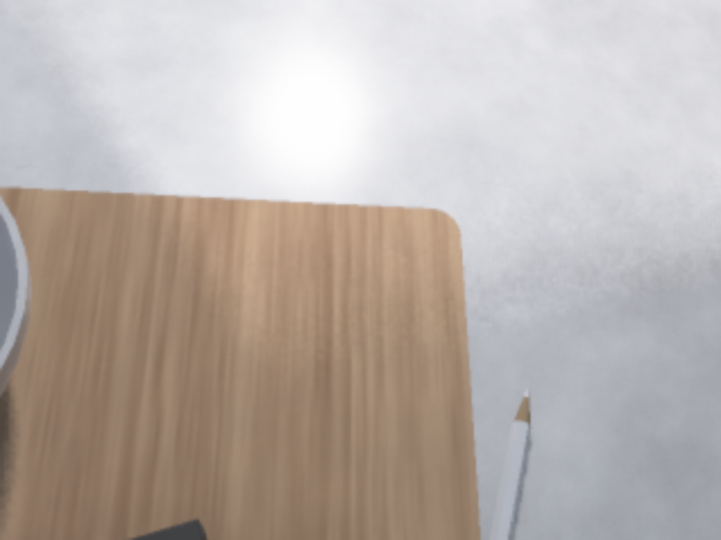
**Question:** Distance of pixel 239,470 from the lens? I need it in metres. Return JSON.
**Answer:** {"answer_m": 0.348}

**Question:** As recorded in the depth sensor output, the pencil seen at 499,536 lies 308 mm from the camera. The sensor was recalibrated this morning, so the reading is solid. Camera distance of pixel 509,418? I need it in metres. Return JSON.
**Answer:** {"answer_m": 0.338}

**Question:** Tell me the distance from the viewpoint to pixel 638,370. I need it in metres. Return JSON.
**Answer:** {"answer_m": 0.353}

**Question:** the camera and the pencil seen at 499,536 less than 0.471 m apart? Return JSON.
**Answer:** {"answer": true}

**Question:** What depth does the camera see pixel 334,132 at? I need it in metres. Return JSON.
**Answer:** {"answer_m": 0.395}

